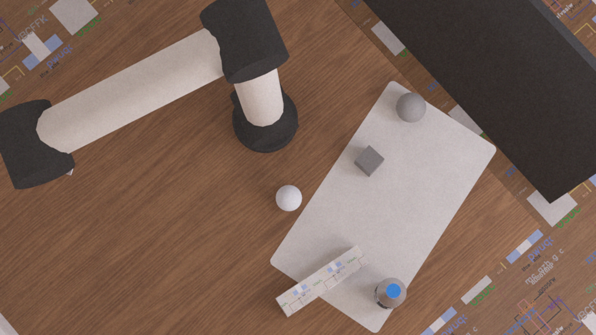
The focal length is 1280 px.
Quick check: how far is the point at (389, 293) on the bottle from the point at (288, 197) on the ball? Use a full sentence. Measured in 3D, the distance from the point at (389, 293) on the bottle to the point at (288, 197) on the ball is 31cm.
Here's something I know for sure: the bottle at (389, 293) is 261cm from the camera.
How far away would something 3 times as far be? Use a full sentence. That comes to 783cm.
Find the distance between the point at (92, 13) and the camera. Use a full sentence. The distance from the camera to the point at (92, 13) is 380cm.
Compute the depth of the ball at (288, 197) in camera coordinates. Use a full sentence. The depth at the ball at (288, 197) is 273cm.
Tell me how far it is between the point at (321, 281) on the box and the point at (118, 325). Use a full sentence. Measured point to point, the point at (321, 281) on the box and the point at (118, 325) are 45cm apart.
